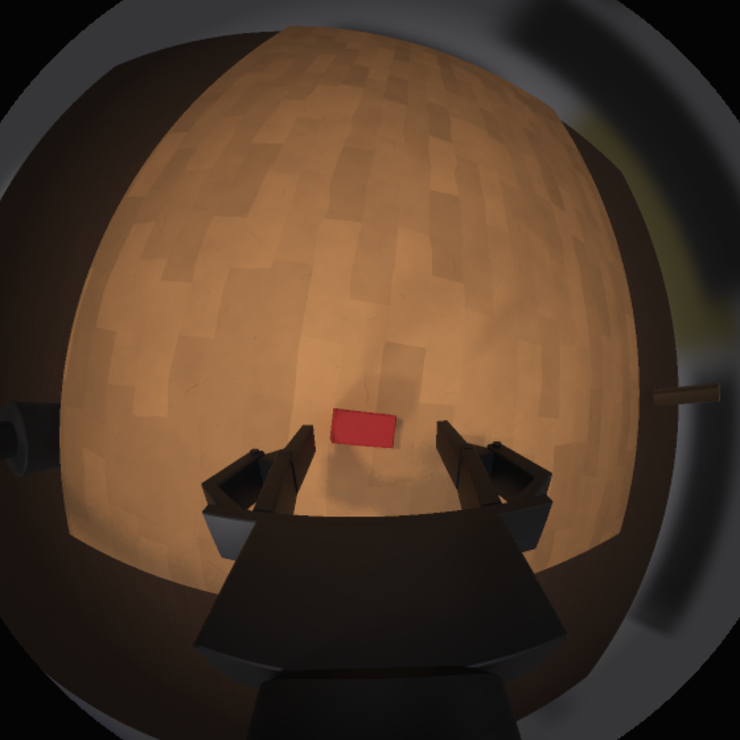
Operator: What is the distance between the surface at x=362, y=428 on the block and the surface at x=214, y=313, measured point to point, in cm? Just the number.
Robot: 15.4
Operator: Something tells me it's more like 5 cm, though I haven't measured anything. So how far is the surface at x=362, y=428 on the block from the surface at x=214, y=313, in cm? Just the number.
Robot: 15.4
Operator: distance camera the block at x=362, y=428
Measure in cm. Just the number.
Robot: 19.3
